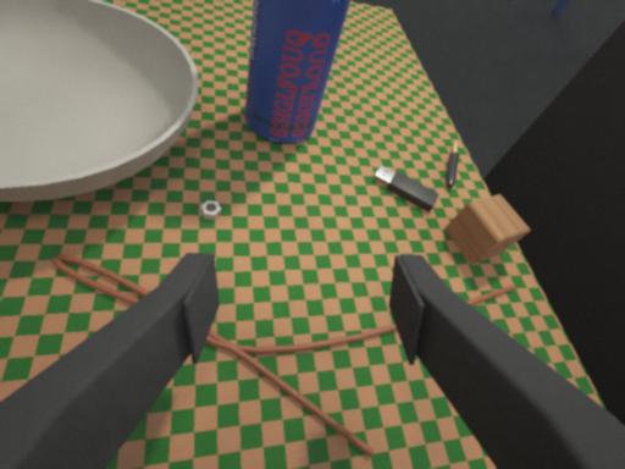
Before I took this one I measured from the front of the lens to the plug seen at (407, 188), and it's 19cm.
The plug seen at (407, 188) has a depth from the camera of 19cm.
